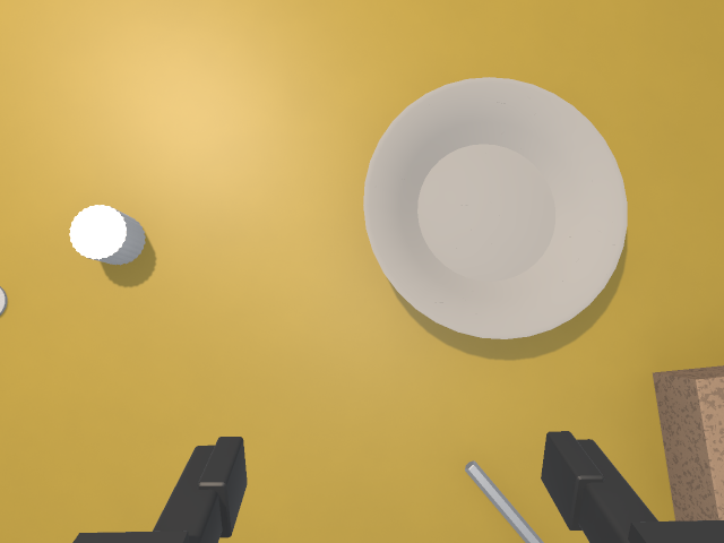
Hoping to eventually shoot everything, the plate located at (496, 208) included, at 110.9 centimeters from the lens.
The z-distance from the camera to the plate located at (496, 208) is 26.6 centimeters.
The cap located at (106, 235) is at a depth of 23.5 centimeters.
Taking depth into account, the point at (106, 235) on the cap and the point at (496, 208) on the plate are 21.4 centimeters apart.
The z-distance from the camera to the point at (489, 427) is 25.5 centimeters.
